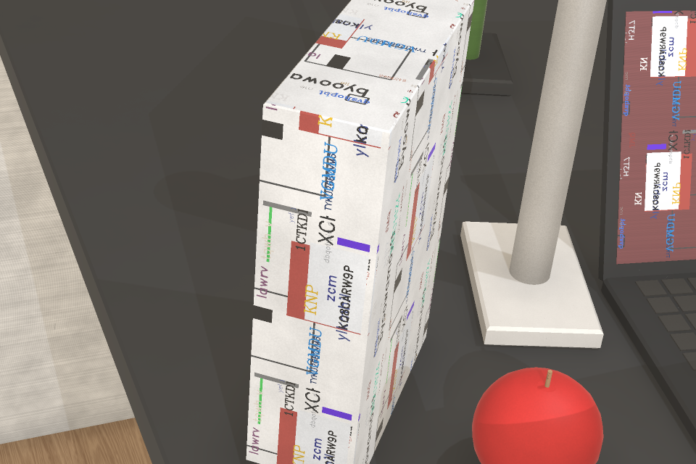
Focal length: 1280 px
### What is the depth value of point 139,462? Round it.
Roughly 191 cm

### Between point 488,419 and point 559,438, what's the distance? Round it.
Roughly 4 cm

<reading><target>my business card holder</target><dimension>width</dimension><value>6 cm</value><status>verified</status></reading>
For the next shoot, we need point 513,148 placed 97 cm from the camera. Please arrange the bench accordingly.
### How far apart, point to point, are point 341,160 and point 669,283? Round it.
Roughly 37 cm

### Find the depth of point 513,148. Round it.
Roughly 102 cm

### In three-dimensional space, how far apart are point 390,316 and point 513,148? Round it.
Roughly 39 cm

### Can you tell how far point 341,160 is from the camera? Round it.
Roughly 57 cm

